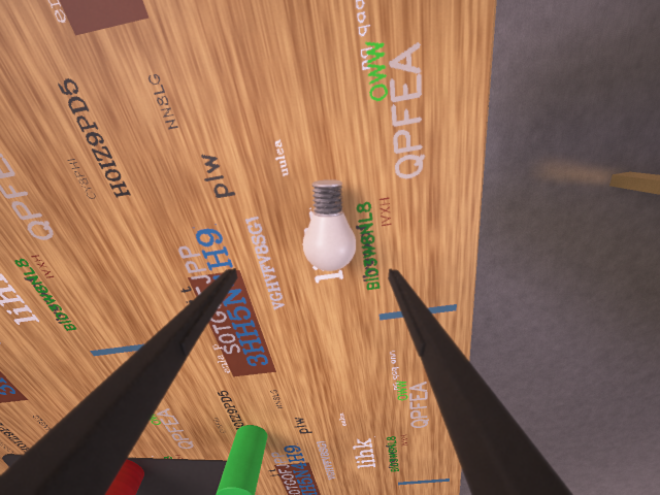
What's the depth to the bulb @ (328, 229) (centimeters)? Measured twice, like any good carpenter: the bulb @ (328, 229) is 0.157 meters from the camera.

15.7cm

